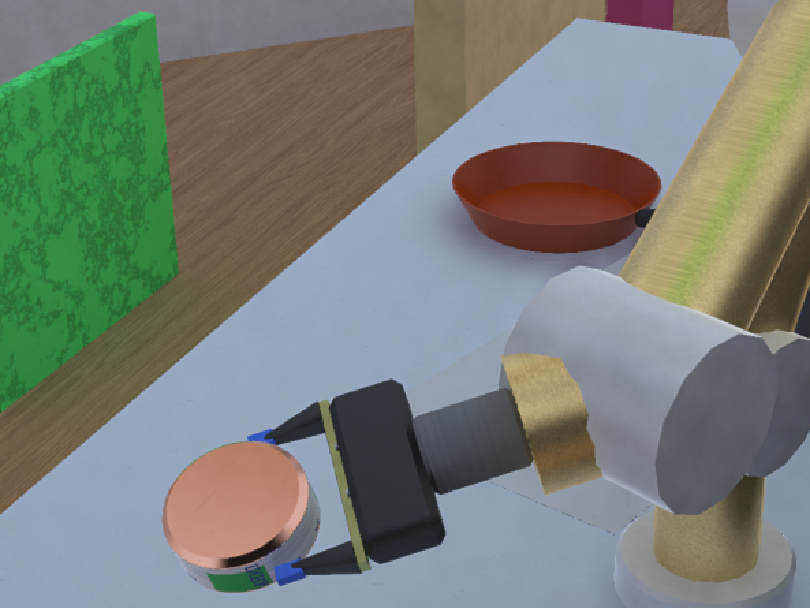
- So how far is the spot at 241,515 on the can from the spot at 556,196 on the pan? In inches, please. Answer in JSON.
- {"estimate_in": 44.8}
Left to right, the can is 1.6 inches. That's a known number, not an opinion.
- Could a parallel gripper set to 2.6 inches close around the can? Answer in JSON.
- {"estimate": true}
